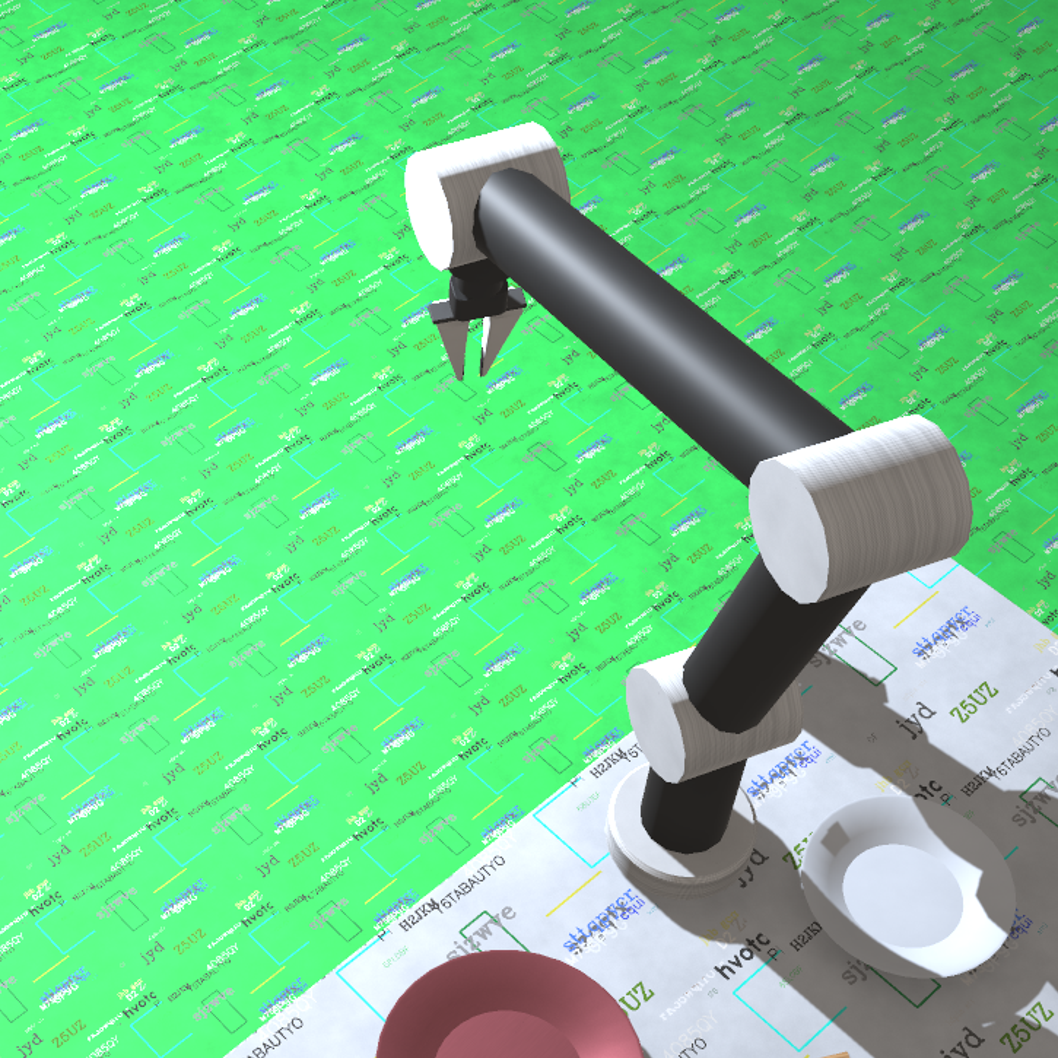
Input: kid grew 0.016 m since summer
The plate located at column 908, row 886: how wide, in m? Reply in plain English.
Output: 0.18 m, roughly.
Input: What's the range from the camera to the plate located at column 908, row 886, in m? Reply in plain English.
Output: Somewhere near 1.8 m.
